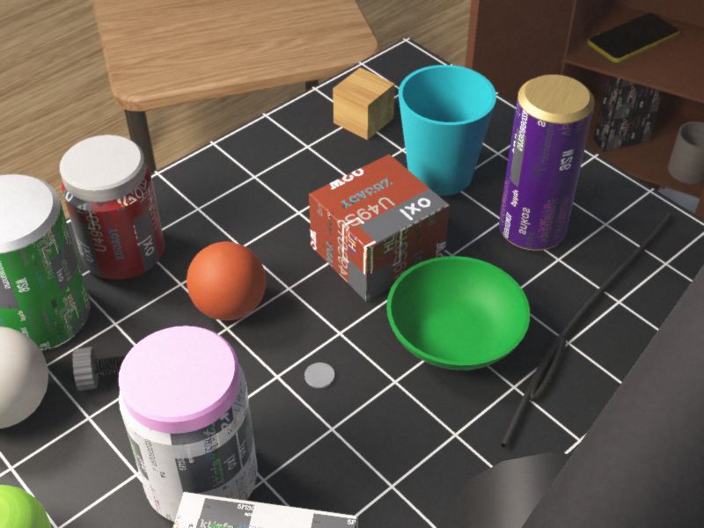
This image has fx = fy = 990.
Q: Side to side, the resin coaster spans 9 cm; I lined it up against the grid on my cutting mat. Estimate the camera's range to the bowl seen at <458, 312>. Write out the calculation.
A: Physical size ≈ 9.9 cm
Endpoints: (387, 313), (529, 313)
Size in pixels = 529 - 387 = 142 px
Depth = focal length * physical size / size in pixels = 990 * 9.9 / 142 = 69.0 cm
